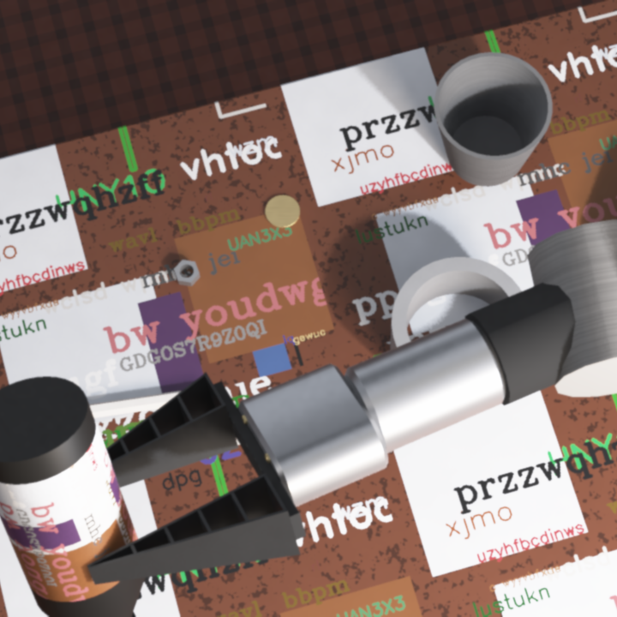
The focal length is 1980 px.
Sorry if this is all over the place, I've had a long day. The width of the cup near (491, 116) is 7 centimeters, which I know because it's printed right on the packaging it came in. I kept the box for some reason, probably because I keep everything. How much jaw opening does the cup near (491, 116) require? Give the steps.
Physical span ≈ 7.0 cm (from the question)
There's nothing to calculate: the width is 7.0 cm.
